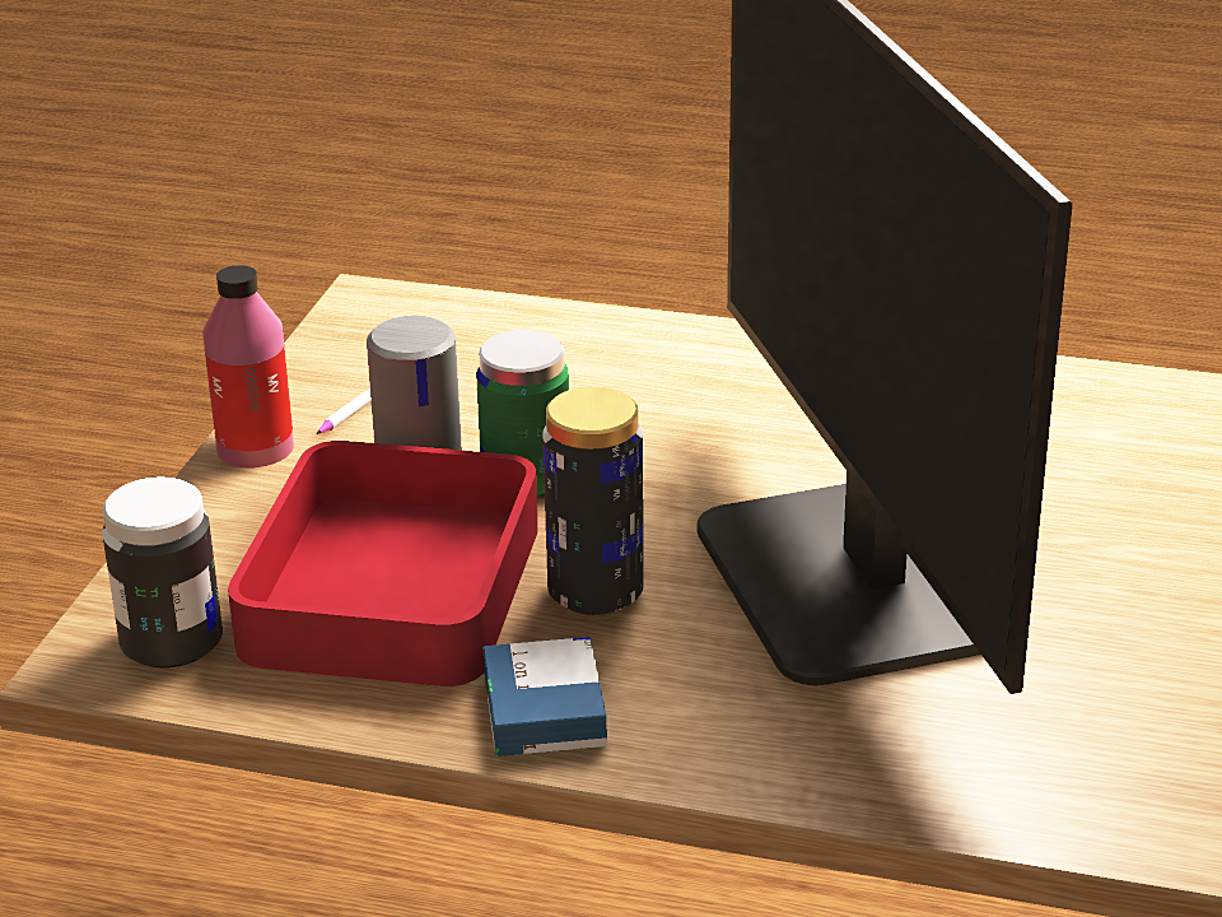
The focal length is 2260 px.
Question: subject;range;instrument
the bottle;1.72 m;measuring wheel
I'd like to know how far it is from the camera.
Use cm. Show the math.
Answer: Depth = 172.0 cm (your figure)
No estimate is needed, so the answer is 172.0 cm.
